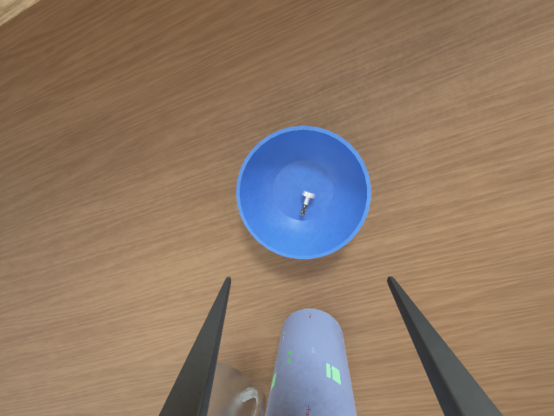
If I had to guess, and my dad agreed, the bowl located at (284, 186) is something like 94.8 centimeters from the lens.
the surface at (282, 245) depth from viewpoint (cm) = 21.2
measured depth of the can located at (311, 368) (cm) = 17.4
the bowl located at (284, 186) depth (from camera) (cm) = 22.6
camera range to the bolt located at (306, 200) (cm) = 21.7
